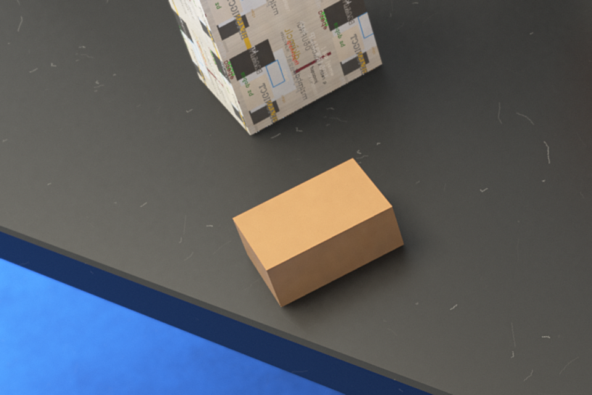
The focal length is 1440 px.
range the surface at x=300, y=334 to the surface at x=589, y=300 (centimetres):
12
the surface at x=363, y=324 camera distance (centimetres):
62
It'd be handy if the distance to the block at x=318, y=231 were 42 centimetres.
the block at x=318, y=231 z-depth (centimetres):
63
